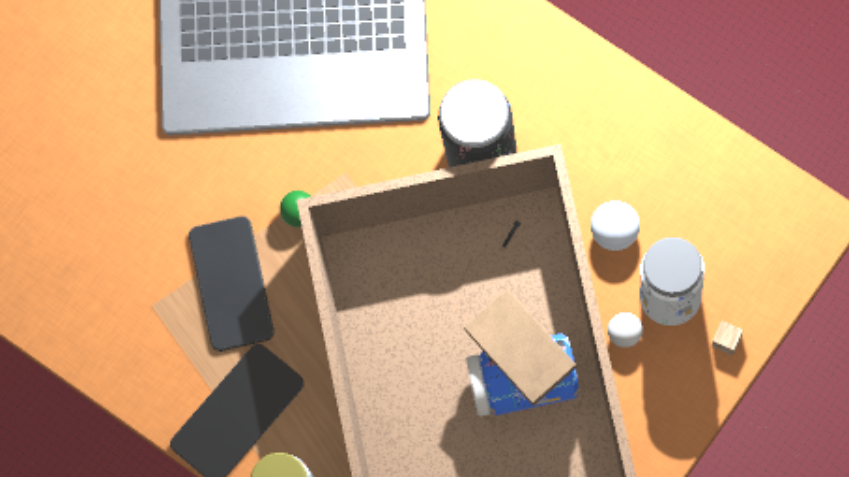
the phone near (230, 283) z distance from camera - 275 centimeters.
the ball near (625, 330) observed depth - 270 centimeters.
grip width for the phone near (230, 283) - 7 centimeters.
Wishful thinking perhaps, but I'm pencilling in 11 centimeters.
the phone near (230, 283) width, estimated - 7 centimeters.
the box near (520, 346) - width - 6 centimeters.
